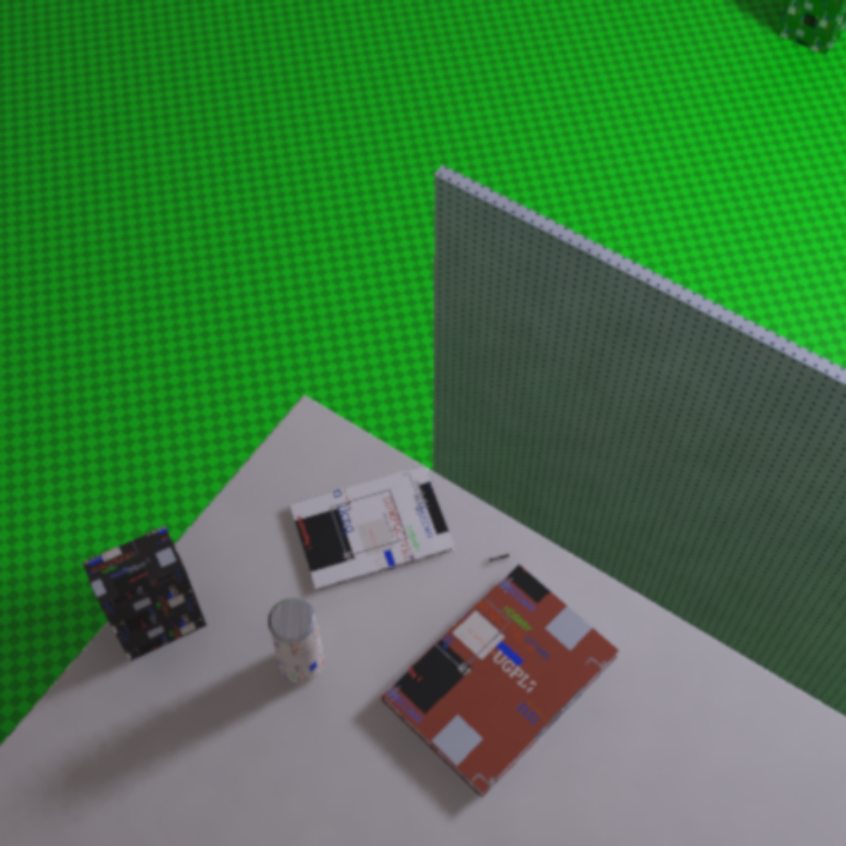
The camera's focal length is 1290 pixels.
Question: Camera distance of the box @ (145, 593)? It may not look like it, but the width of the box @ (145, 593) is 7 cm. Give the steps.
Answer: Physical size = 7.0 cm (as stated)
Opposite edges: (105, 612), (187, 575)
Size in pixels = √((187 - 105)² + (612 - 575)²) = 90 px
Depth = focal length × physical size / size in pixels = 1290 × 7.0 / 90 = 100.3 cm
